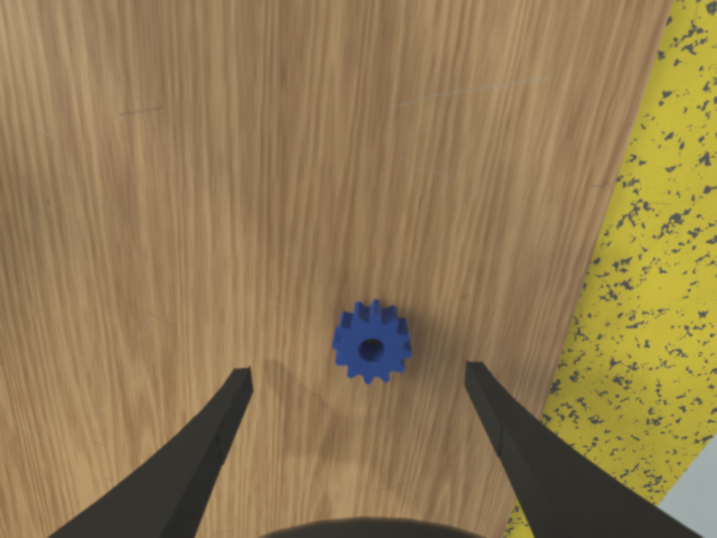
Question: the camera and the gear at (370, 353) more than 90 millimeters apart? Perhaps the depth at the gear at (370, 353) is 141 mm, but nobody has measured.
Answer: Yes.

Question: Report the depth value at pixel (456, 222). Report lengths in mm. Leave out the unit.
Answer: 126

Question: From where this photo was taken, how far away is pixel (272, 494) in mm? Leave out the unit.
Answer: 169

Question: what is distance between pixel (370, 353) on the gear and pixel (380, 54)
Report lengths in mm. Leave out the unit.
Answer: 96

